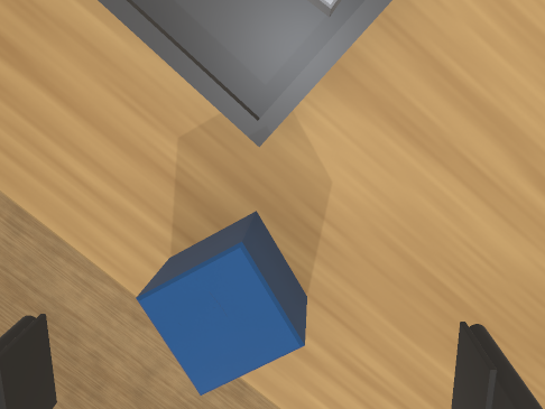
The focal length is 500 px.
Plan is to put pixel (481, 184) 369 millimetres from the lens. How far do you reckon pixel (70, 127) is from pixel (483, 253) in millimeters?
189
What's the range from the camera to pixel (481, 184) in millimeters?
210
